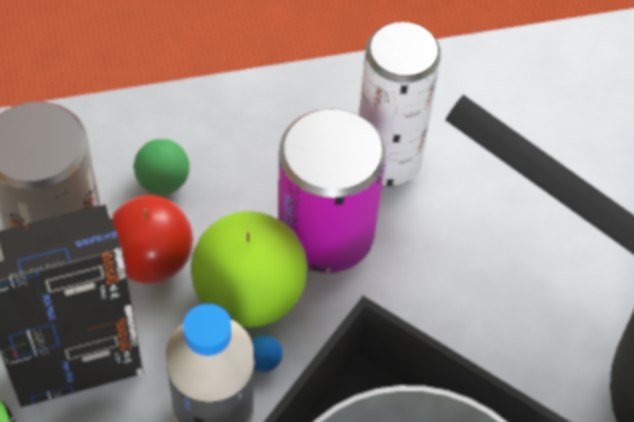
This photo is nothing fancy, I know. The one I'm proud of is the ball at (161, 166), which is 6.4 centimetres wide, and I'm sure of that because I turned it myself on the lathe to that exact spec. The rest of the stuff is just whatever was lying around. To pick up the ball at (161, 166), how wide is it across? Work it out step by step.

Real size = 6.4 cm, as given
There's nothing to calculate: the width is 6.4 cm.
